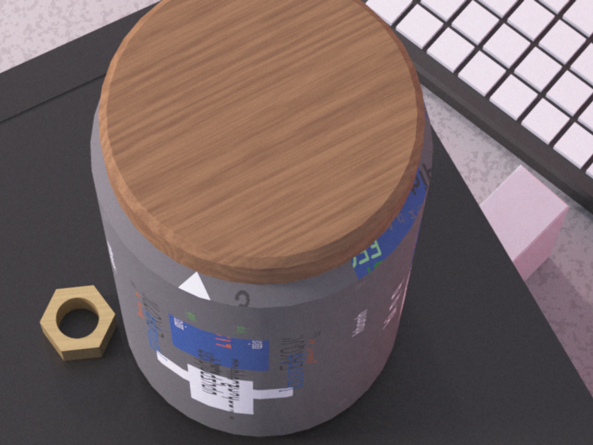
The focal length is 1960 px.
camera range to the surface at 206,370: 0.518 metres
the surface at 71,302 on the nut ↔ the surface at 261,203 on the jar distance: 0.151 metres
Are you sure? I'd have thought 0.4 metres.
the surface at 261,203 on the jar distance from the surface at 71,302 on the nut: 0.151 metres
